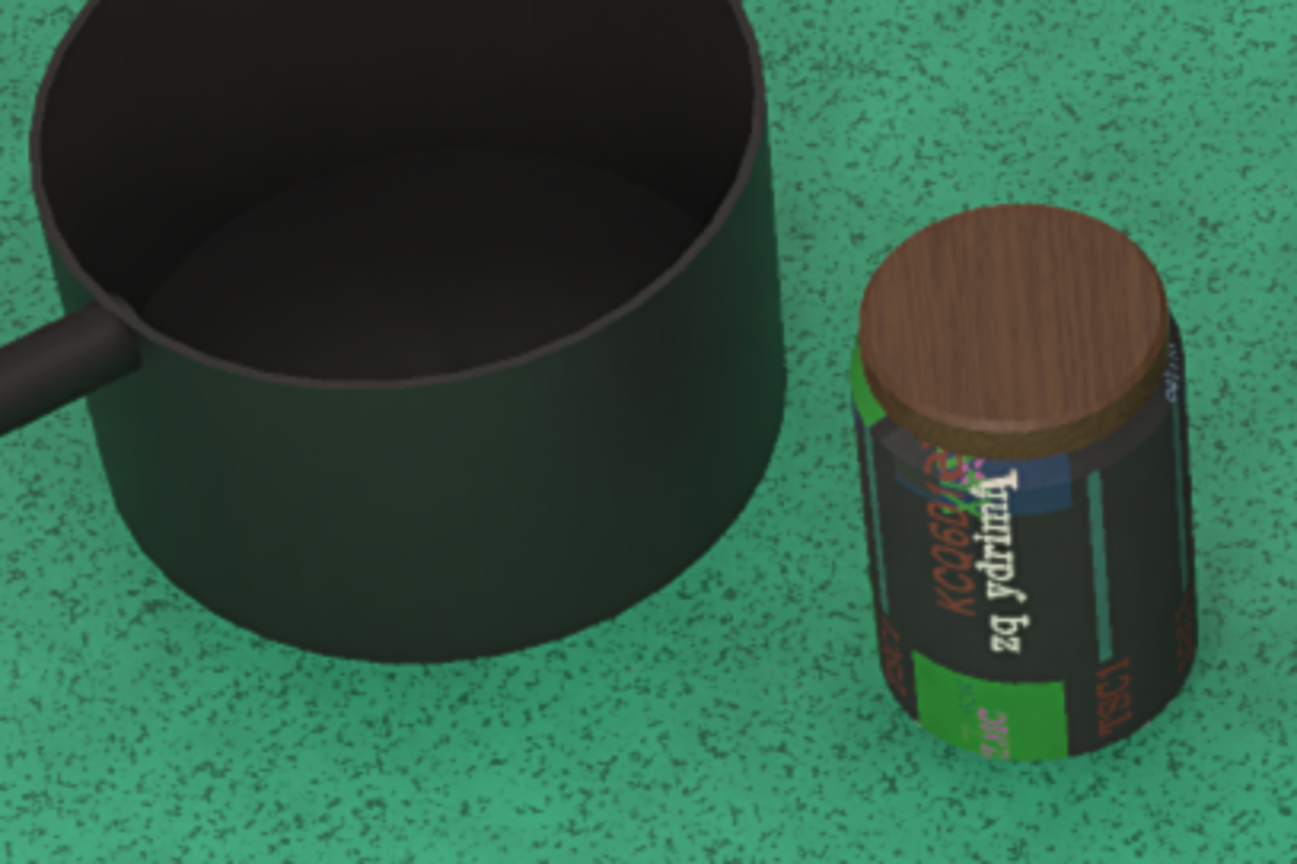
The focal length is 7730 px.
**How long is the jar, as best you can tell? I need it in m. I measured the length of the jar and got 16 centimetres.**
It's 0.16 m.

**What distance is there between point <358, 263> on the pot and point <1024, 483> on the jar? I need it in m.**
0.31 m

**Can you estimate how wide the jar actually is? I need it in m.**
0.09 m

